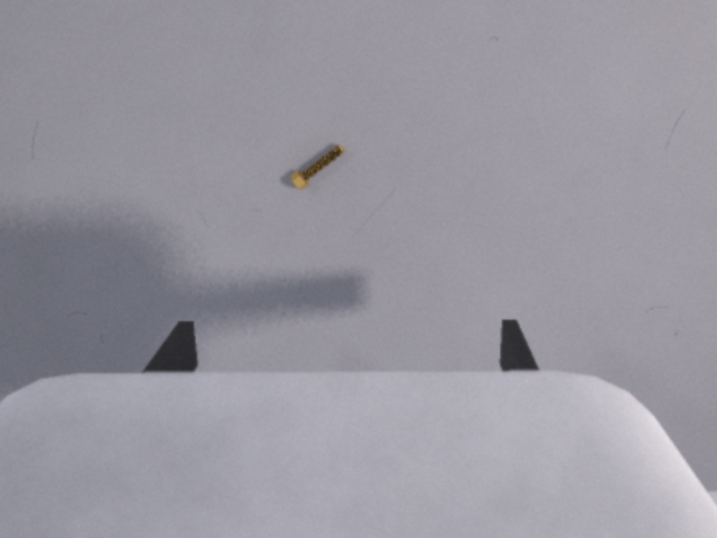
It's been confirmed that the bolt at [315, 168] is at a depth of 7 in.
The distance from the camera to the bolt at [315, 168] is 7 in.
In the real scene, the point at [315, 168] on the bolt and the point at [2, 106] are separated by 3 in, point to point.
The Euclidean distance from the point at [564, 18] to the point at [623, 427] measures 5 in.
